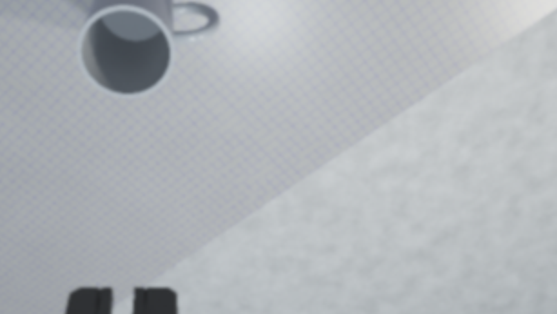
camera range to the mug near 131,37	45.8cm.
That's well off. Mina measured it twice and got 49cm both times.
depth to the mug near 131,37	49cm.
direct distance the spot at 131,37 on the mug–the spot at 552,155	157.1cm.
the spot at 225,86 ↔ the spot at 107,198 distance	19.9cm.
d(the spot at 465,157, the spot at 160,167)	130.1cm.
